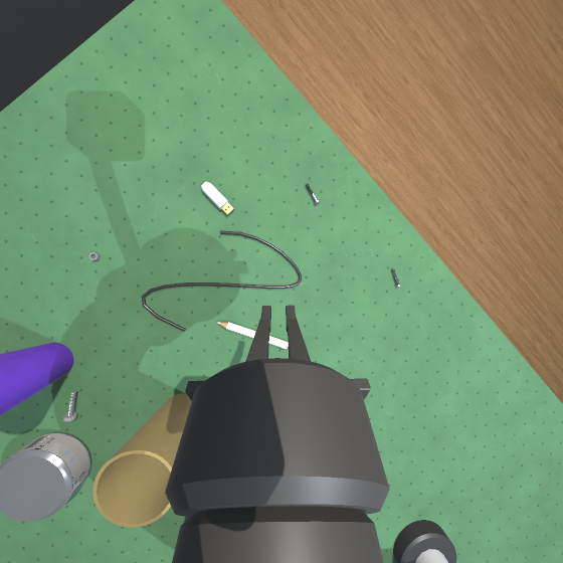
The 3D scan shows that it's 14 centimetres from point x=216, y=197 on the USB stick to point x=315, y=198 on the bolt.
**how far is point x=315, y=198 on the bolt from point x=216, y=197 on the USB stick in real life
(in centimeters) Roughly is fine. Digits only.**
14

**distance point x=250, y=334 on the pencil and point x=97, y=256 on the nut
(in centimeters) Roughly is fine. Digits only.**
23

